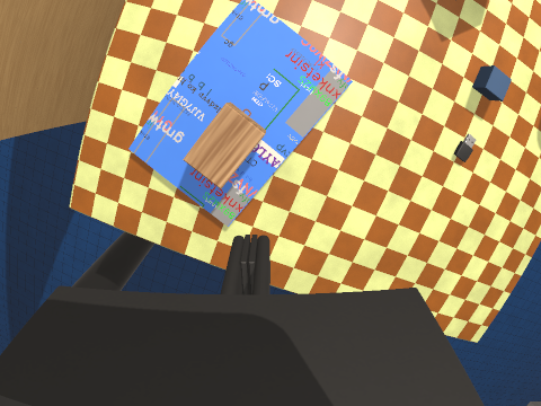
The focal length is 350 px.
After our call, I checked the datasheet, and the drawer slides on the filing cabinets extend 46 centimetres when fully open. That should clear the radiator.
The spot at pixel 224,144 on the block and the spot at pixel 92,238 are 108 centimetres apart.
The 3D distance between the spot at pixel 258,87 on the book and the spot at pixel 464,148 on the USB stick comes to 24 centimetres.
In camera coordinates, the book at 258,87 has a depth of 32 centimetres.
